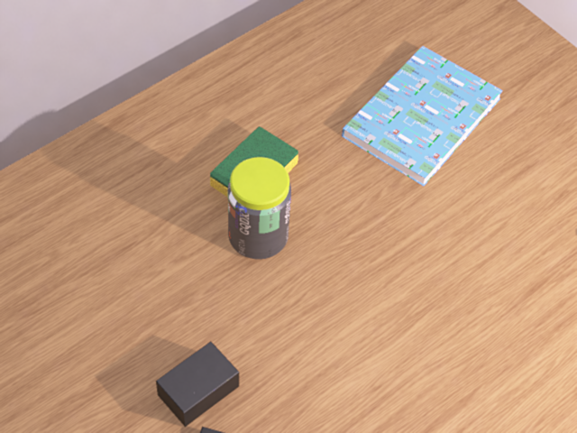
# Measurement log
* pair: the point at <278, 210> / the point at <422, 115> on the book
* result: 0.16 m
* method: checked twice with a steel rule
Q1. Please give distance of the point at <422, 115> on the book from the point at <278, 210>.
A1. A string stretched from the point at <422, 115> on the book to the point at <278, 210> would measure 0.16 m.

